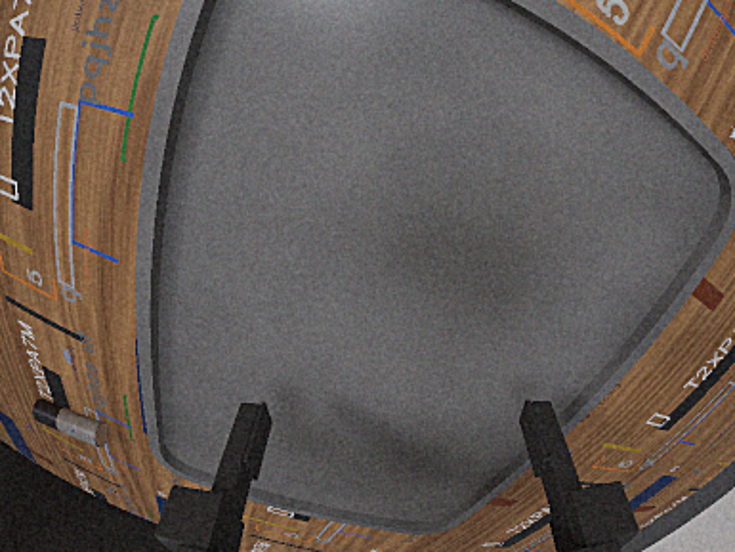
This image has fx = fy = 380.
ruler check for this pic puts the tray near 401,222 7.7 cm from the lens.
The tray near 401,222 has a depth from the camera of 7.7 cm.
